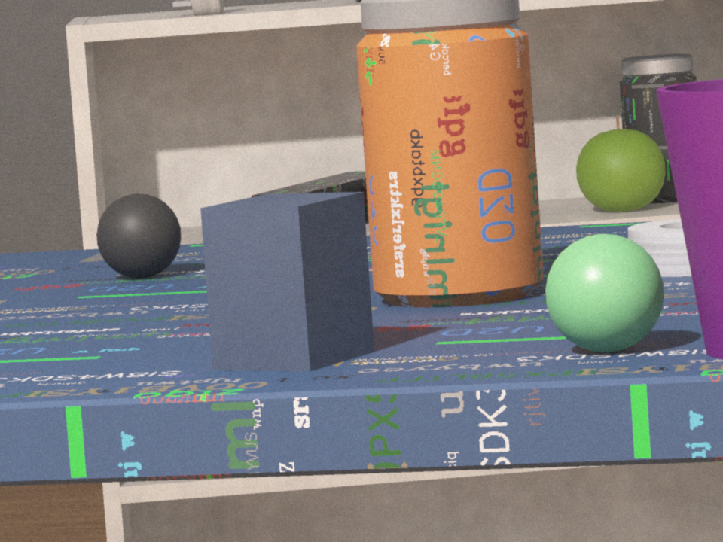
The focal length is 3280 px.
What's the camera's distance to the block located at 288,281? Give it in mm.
1193mm
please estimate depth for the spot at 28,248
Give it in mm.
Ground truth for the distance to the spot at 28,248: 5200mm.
5200mm
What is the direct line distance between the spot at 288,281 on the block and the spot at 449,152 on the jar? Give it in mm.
154mm
